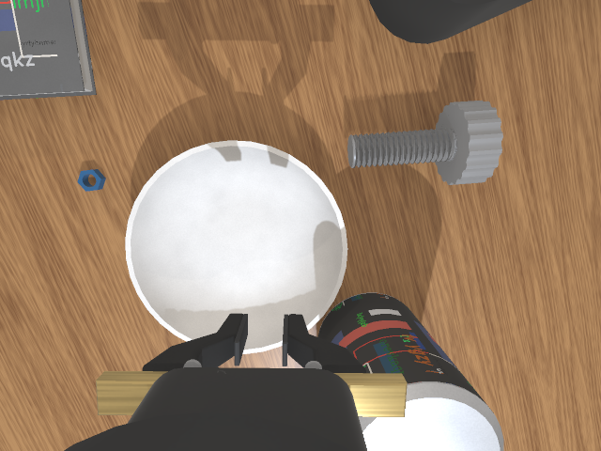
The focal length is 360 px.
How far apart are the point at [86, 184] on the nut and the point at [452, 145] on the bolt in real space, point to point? 22 cm
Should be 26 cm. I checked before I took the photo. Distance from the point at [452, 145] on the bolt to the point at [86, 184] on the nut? 26 cm
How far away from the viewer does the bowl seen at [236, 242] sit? 28 cm
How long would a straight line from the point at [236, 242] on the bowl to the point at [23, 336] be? 19 cm
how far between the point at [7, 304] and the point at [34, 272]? 4 cm
